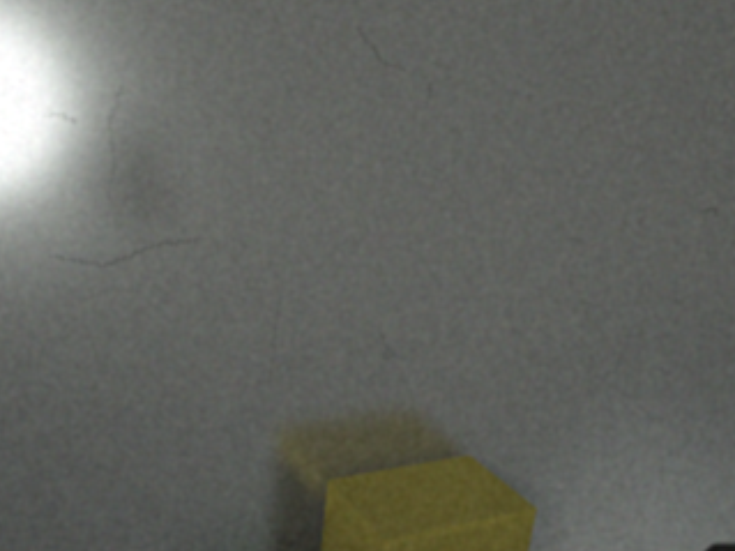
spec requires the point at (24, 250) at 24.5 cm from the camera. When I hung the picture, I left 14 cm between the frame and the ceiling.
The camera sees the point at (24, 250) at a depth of 16.4 cm.
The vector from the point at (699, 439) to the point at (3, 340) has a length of 20.4 cm.
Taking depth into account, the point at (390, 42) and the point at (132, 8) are 5.3 cm apart.
